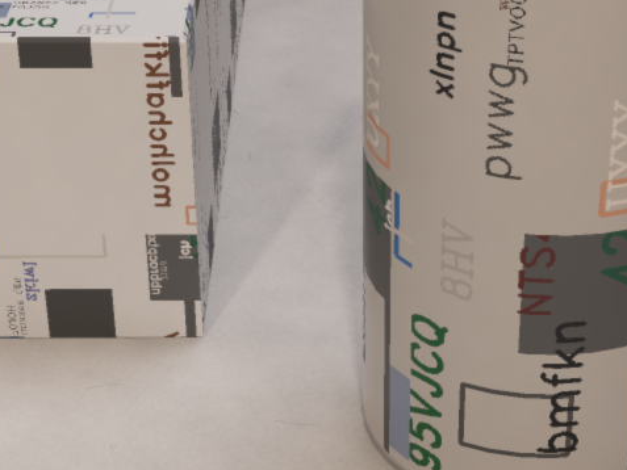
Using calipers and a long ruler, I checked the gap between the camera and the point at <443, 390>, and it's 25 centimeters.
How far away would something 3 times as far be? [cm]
75 centimeters
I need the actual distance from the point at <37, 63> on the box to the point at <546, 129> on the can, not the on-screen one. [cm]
8.8 centimeters
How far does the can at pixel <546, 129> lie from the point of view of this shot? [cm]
22.3 centimeters
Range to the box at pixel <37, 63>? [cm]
27.4 centimeters
